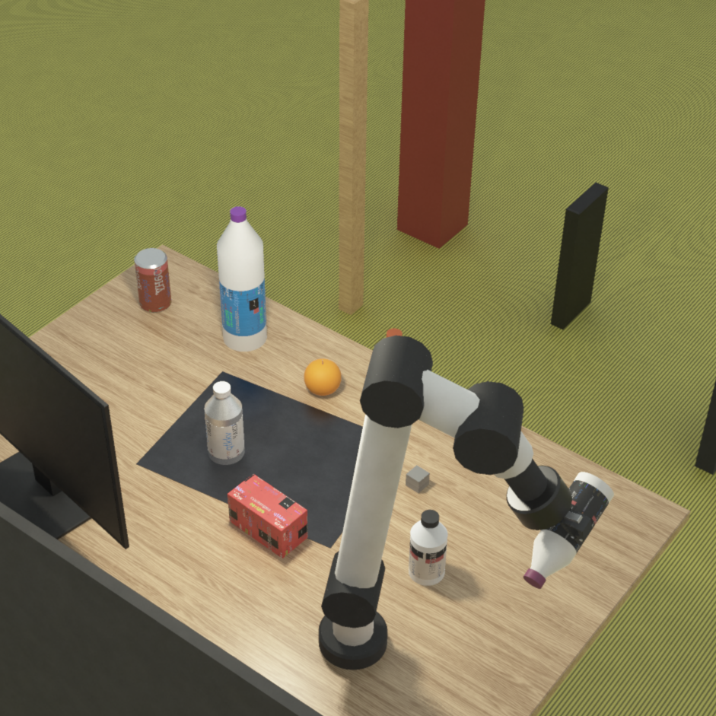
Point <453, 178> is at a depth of 4.3 meters.
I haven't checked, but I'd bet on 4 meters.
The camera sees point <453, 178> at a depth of 4.3 meters.
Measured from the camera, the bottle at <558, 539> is 2 meters away.
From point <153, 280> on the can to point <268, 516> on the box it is 0.7 meters.
